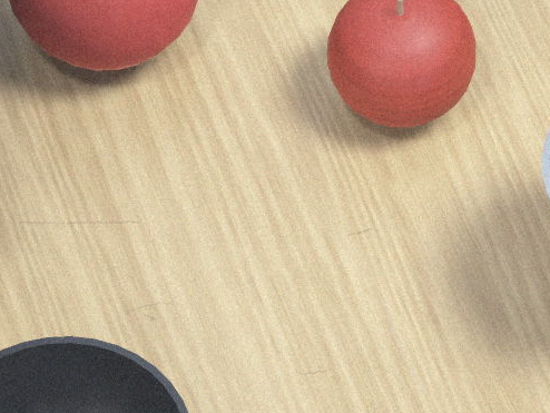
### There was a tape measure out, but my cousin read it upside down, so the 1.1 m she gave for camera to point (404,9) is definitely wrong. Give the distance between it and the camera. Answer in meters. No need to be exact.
~1.4 m

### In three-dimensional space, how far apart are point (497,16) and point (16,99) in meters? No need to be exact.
~0.2 m

